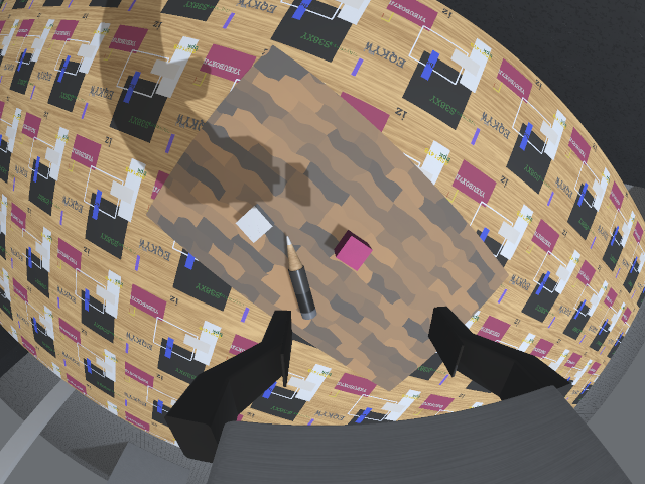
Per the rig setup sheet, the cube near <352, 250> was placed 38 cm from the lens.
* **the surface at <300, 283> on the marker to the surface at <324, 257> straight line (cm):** 5.2
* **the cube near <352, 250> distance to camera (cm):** 38
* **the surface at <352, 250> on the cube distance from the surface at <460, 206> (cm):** 19.2
